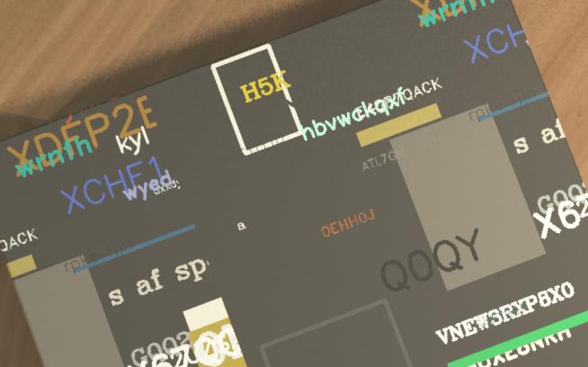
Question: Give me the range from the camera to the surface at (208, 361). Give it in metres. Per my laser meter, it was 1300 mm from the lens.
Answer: The camera is 1.3 m from the surface at (208, 361).

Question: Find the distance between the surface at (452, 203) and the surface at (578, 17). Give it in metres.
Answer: 0.148 m

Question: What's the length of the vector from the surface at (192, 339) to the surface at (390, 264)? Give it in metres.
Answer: 0.099 m

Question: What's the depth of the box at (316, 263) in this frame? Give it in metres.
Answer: It's 1.305 m away.

